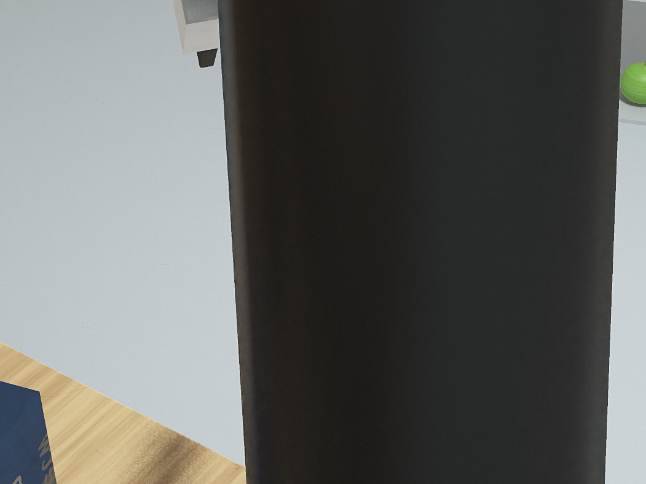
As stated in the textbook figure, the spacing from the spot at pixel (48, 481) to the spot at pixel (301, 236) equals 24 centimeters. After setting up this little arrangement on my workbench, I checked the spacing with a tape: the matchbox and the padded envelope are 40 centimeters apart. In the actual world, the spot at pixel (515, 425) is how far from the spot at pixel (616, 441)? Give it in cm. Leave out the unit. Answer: 141.6
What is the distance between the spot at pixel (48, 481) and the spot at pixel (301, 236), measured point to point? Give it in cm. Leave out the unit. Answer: 24
